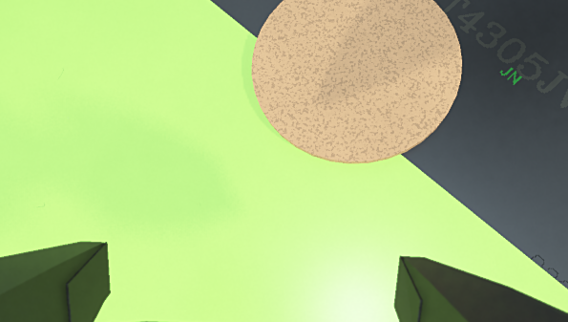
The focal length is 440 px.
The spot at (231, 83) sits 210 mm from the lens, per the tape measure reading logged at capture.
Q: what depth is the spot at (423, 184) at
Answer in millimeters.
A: roughly 185 mm
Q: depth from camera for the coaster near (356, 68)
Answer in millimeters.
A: roughly 198 mm
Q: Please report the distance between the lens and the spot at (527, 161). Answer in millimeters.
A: roughly 182 mm
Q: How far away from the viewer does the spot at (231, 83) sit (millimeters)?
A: 210 mm
